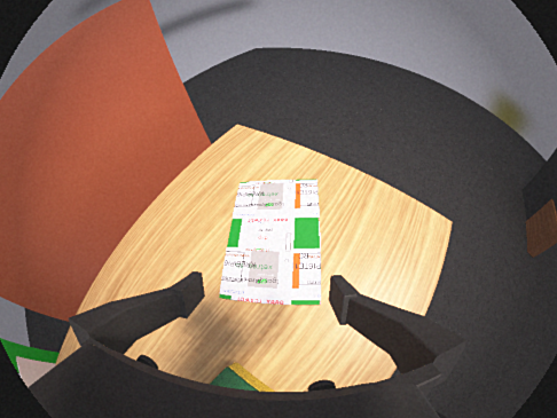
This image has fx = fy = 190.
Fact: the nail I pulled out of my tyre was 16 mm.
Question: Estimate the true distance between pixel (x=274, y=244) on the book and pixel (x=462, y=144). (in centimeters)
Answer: roughly 249.2 cm

